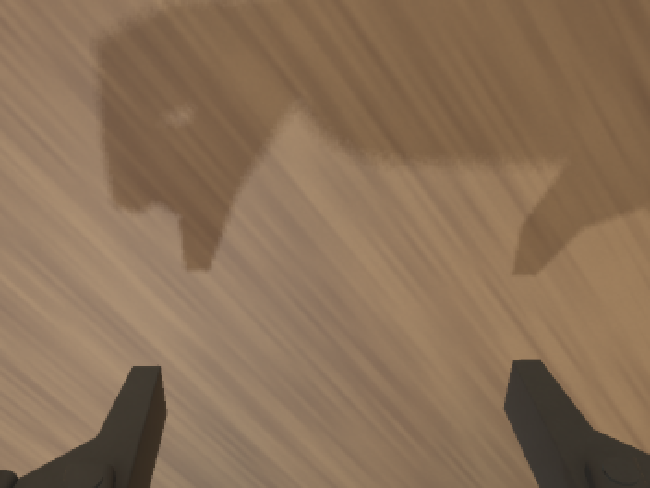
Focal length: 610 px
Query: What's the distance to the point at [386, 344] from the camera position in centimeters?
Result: 14 cm.
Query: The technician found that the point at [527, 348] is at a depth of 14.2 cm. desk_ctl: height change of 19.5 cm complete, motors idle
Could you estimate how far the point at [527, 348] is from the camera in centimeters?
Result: 14.2 cm.
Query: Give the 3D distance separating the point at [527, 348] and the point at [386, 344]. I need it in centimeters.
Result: 3.2 cm.
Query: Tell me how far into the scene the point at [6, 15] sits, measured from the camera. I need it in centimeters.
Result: 10.1 cm.
